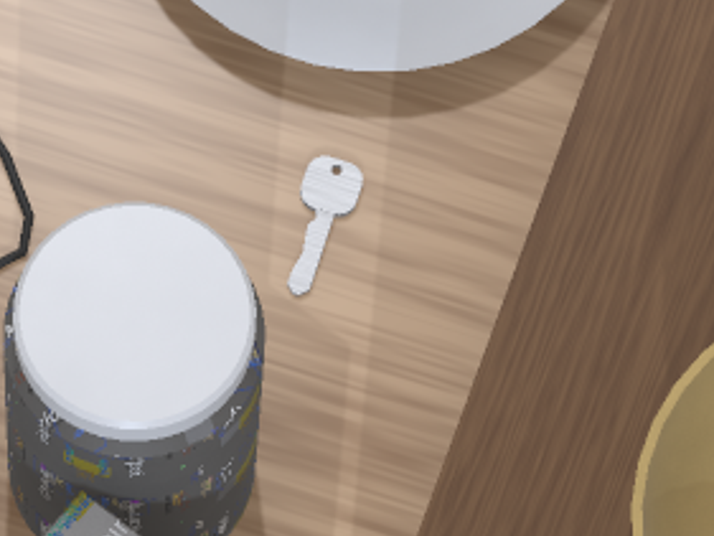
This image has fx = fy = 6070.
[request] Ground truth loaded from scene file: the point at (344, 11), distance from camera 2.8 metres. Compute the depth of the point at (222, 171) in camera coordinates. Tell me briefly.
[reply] Depth: 2.78 metres.
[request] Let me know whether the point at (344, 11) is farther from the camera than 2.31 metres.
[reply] yes
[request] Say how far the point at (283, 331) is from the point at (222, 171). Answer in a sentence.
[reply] I get 0.08 metres.
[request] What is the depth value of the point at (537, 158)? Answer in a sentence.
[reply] That's 2.79 metres.
